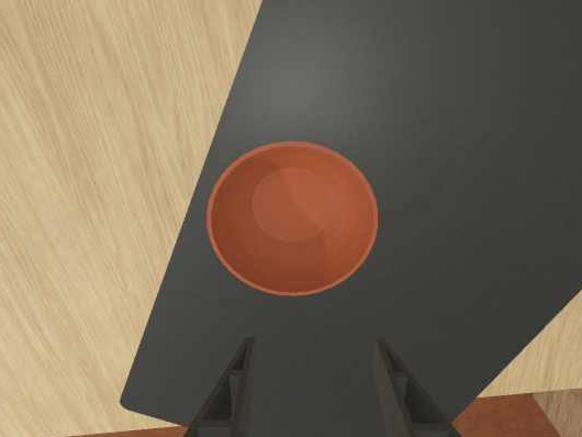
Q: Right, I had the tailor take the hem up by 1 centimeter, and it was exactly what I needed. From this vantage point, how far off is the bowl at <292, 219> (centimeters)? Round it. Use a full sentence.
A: Measured from the camera, the bowl at <292, 219> is 29 centimeters away.
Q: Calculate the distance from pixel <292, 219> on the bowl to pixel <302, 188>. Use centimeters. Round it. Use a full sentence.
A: The straight-line distance between pixel <292, 219> on the bowl and pixel <302, 188> is 3 centimeters.
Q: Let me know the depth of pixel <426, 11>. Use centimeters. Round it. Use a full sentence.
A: The range from the camera to pixel <426, 11> is 23 centimeters.
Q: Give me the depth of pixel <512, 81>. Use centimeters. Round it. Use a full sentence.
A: The depth of pixel <512, 81> is 25 centimeters.
